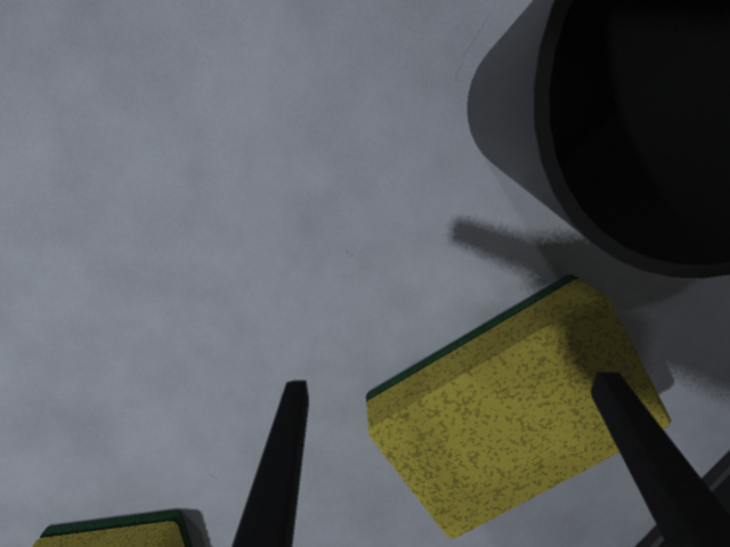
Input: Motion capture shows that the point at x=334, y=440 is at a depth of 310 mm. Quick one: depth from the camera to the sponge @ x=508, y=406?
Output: 259 mm
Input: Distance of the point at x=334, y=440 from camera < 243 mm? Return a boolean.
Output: false
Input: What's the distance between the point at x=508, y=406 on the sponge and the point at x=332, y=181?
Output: 158 mm
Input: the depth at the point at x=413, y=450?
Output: 266 mm
